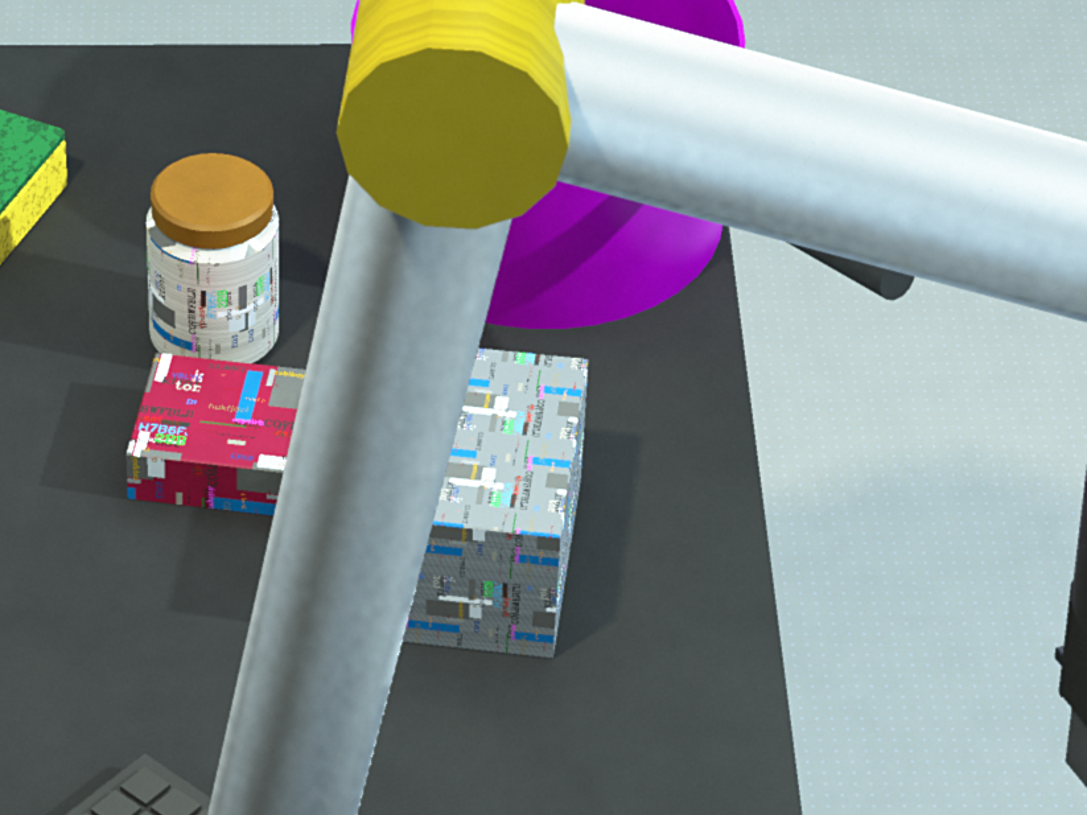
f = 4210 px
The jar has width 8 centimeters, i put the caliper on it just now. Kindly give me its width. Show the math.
True size ≈ 8.0 cm (from the question)
Answer: 8.0 cm
